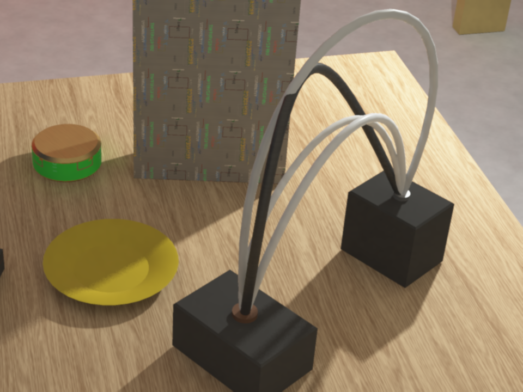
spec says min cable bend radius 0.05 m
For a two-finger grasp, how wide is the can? 0.08 m
